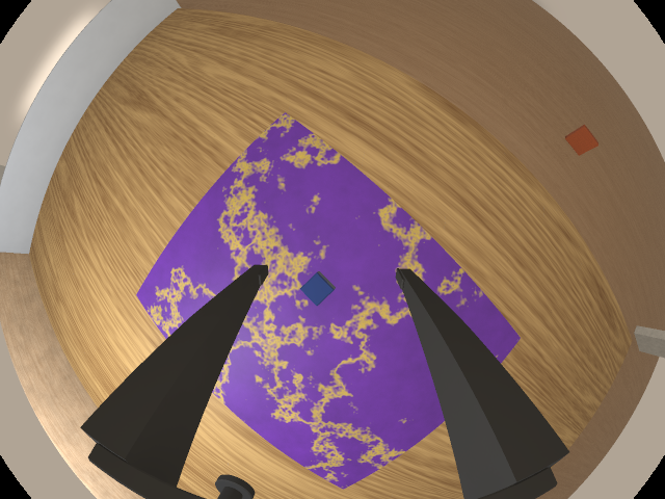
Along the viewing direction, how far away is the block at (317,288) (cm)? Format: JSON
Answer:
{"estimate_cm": 30.8}
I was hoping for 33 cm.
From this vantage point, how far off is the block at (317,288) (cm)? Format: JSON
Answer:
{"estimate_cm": 30.8}
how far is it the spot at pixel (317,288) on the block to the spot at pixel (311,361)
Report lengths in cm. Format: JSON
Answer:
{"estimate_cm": 11.9}
